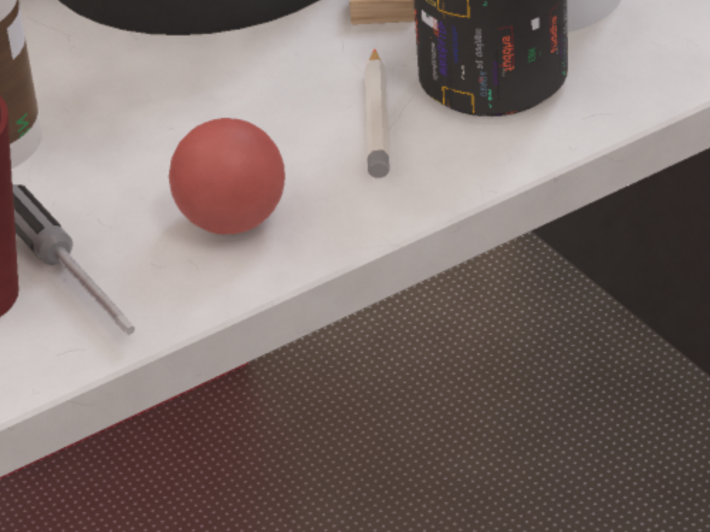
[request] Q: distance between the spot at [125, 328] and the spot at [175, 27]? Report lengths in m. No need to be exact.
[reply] About 0.26 m apart.
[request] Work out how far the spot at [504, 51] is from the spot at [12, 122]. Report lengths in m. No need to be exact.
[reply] I get 0.25 m.
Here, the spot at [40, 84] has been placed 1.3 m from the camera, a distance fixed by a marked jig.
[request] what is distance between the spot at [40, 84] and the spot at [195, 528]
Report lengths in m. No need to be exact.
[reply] I get 0.88 m.
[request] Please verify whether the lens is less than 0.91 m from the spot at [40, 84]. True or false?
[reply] False.
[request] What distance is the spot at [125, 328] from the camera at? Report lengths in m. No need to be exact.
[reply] 1.12 m from the camera.
